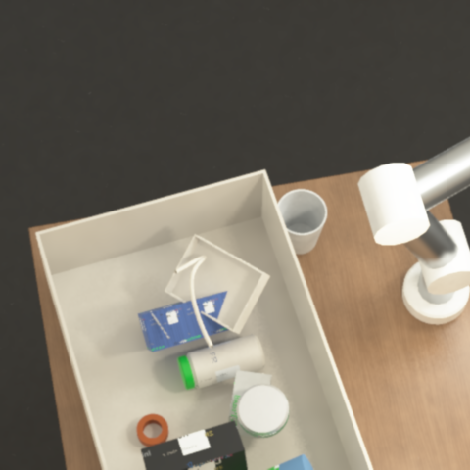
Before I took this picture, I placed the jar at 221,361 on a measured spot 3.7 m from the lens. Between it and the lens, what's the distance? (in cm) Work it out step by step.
Distance ~ 370.0 cm (your figure)
Answer: 370.0 cm
